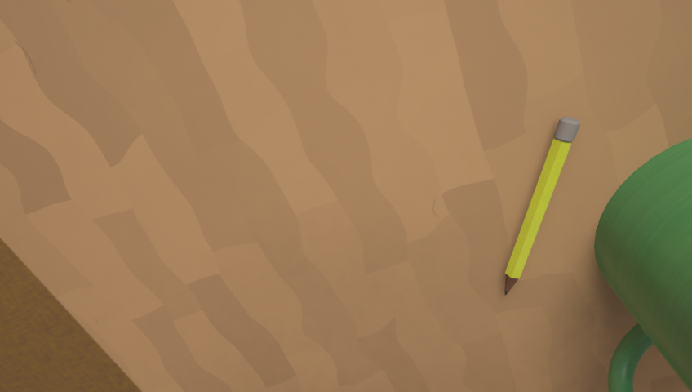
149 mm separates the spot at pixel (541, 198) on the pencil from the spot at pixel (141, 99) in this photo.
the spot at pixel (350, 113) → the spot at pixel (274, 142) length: 30 mm
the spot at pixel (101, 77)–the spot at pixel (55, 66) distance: 16 mm
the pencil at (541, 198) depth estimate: 159 mm
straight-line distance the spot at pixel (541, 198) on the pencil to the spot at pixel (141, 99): 149 mm
